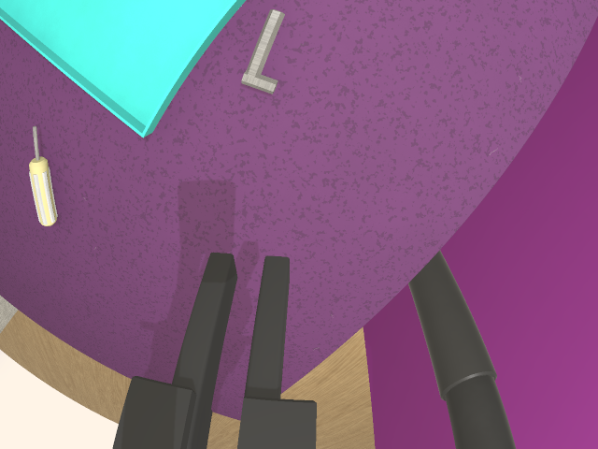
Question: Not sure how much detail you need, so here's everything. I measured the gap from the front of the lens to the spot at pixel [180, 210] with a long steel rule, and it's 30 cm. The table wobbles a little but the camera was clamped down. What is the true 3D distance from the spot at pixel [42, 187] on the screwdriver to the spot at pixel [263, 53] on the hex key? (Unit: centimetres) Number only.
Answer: 31.2

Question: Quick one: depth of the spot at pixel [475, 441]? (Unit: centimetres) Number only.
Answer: 32.8

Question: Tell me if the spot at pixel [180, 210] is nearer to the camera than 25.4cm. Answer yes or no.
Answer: no

